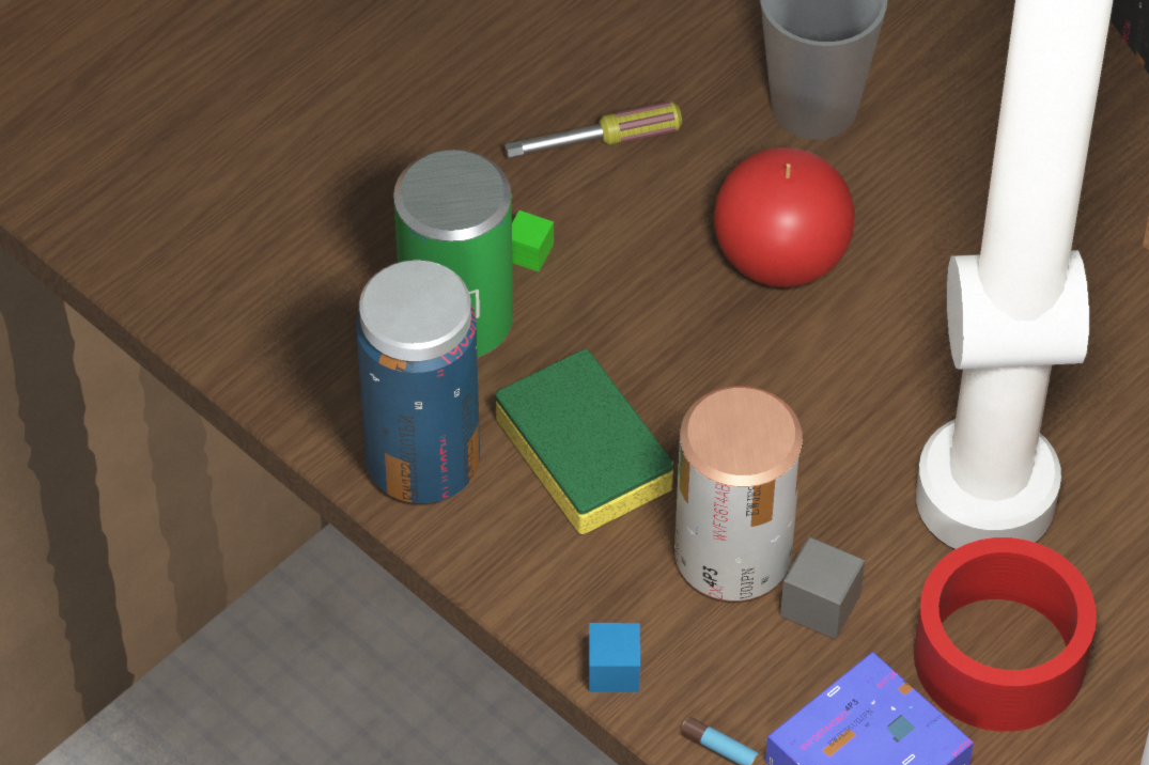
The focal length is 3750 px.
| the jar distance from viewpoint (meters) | 2.03 |
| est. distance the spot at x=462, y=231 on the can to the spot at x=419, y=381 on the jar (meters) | 0.11 |
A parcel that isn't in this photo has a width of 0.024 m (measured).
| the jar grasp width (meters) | 0.06 |
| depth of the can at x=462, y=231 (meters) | 2.09 |
